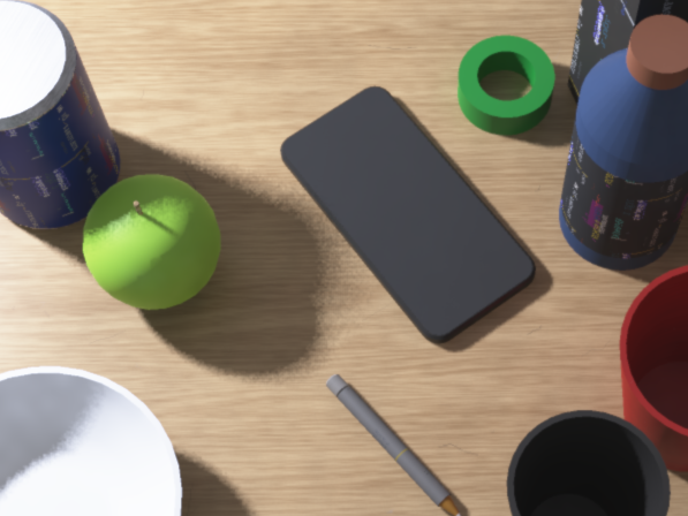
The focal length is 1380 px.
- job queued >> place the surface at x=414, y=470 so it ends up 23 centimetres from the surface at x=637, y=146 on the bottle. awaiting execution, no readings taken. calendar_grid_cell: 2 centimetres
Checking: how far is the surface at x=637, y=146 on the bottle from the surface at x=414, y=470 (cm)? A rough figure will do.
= 19
